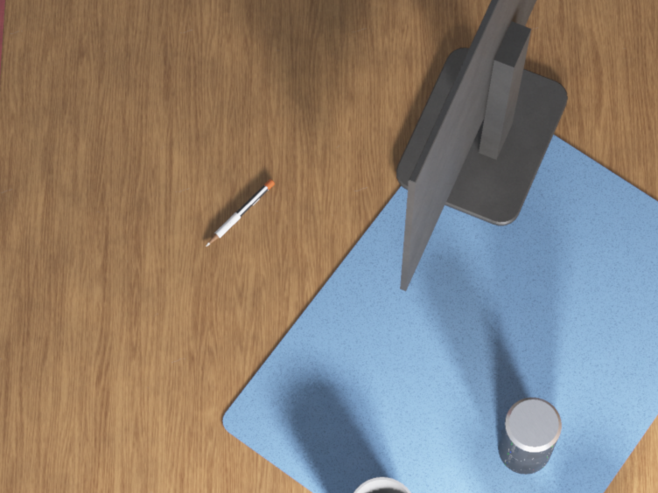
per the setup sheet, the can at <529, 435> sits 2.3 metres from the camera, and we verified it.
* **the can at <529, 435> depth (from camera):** 2.3 metres.
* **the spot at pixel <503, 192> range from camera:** 2.5 metres.
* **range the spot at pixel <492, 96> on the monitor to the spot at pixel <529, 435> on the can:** 0.4 metres.
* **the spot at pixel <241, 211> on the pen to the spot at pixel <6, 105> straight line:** 0.4 metres.
